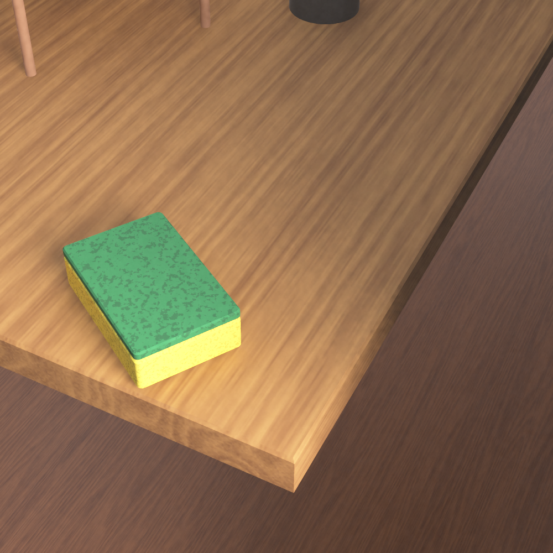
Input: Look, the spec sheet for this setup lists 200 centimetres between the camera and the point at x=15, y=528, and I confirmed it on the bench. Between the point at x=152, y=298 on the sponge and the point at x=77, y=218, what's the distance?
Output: around 17.4 centimetres
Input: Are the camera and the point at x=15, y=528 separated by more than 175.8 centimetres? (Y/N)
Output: Y
